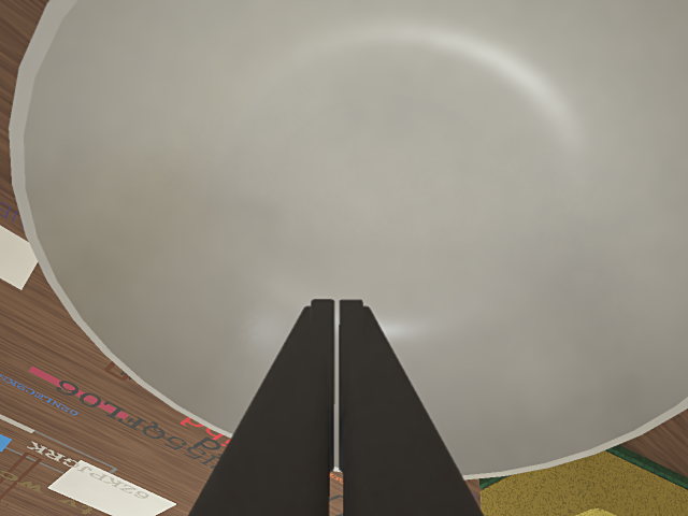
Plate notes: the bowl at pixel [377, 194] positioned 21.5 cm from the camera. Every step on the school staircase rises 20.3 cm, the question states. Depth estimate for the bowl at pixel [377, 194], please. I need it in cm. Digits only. 21.5
